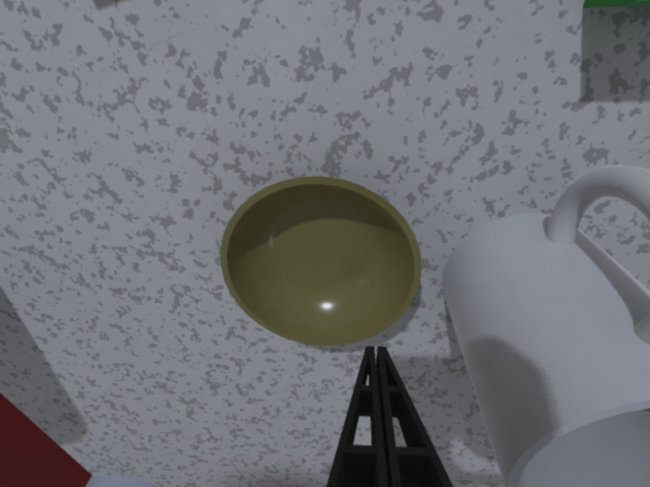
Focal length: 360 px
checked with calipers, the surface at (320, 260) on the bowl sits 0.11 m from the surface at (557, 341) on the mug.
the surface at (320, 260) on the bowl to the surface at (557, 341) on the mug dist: 0.11 m.
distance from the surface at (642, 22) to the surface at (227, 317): 0.233 m.
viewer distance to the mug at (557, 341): 0.109 m.
